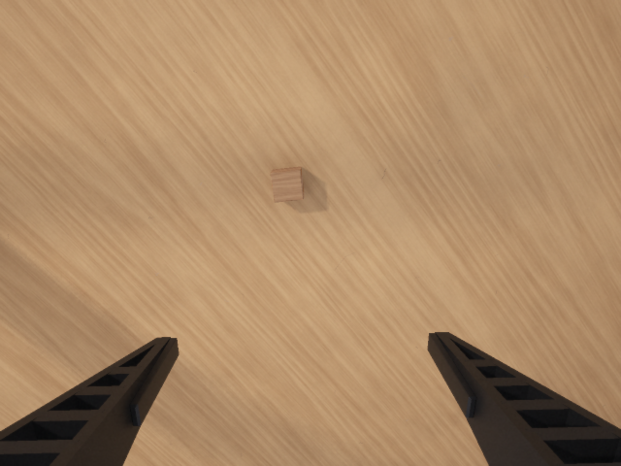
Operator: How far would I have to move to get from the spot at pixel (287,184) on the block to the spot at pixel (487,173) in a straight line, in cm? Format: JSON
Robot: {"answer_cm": 18.7}
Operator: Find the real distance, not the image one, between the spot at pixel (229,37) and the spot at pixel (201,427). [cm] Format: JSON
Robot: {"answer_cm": 41.5}
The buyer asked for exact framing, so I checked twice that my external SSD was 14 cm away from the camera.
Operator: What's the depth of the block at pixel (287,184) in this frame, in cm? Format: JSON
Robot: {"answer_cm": 31.6}
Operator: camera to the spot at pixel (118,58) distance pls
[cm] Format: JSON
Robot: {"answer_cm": 31.2}
